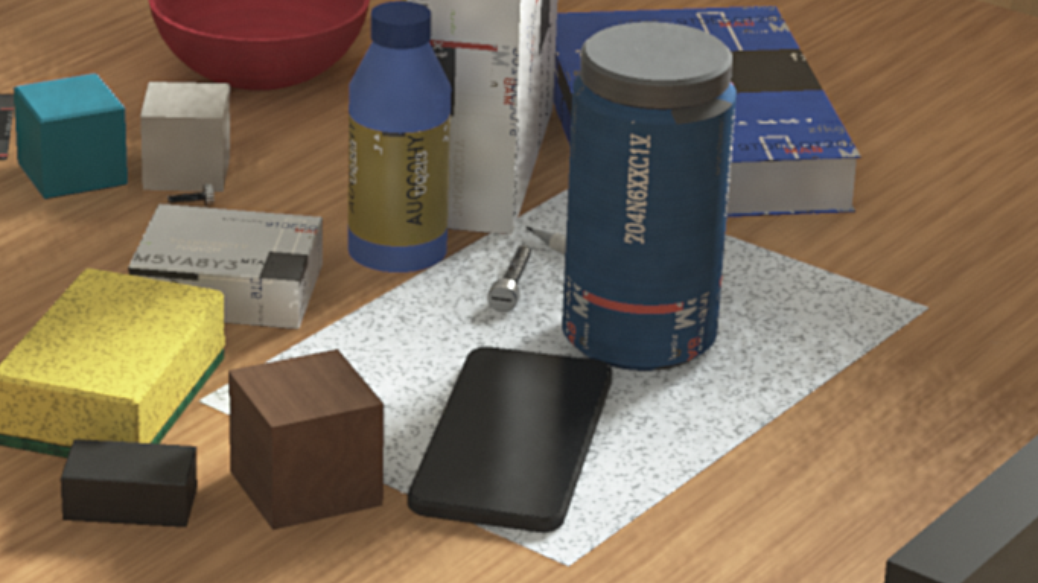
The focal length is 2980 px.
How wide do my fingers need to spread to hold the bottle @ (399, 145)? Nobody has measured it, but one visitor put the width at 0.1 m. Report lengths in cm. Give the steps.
Depth ~ 149.0 cm
Opposite edges: (349, 136), (449, 136)
Size in the image = 449 - 349 = 100 px
Real size = depth * size in the image / focal length = 149.0 * 100 / 2980 = 5.0 cm
